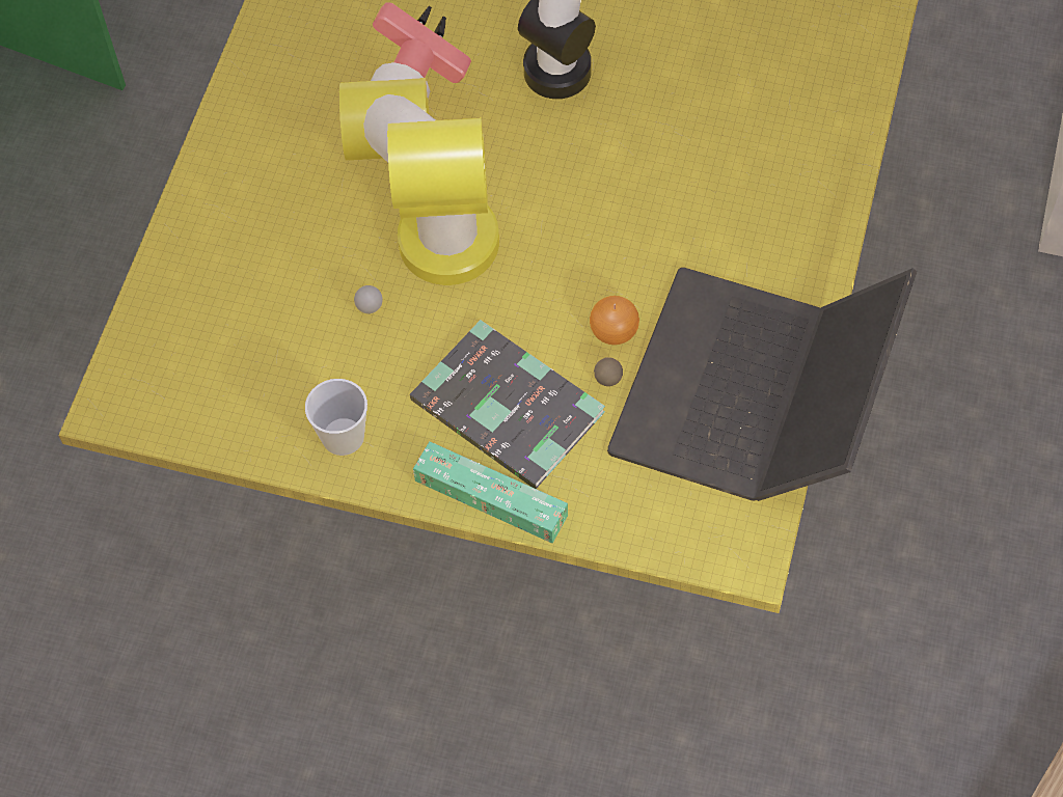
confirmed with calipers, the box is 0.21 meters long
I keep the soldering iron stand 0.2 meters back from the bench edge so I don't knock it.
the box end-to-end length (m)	0.21
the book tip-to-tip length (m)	0.22
